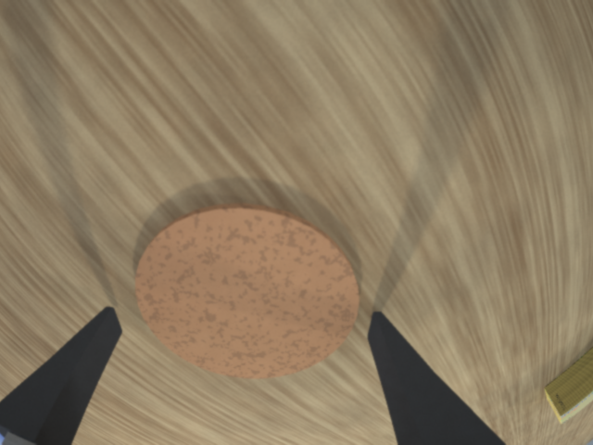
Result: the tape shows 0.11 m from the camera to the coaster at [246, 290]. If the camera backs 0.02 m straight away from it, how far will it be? It works out to 0.13 m.
